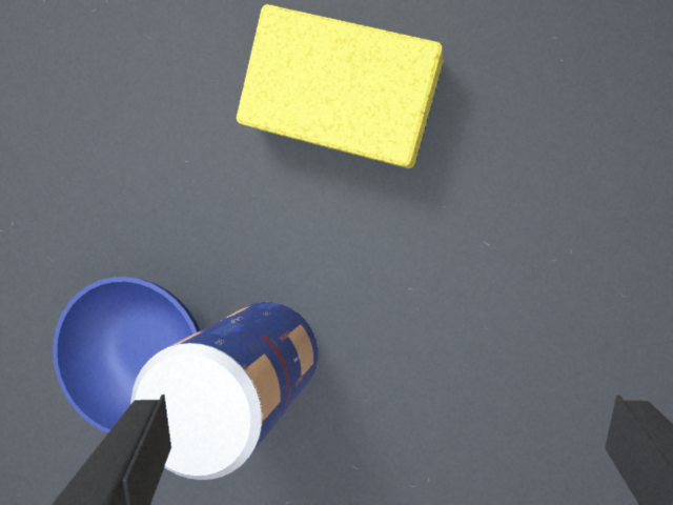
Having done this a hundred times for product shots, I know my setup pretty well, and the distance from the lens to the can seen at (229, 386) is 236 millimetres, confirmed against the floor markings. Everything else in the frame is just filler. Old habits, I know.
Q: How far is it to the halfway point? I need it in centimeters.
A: 11.8 cm
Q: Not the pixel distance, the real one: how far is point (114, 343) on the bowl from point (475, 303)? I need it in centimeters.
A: 21.4 cm
